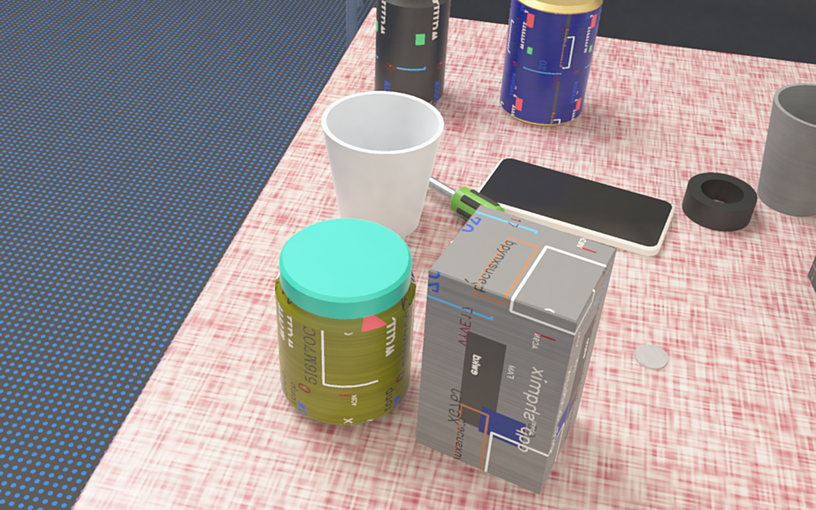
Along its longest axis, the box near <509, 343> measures 13.8 cm.
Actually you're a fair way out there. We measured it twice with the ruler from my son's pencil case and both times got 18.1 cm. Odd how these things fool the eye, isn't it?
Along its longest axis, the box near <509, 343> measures 18.1 cm.
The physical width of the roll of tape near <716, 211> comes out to 6.5 cm.
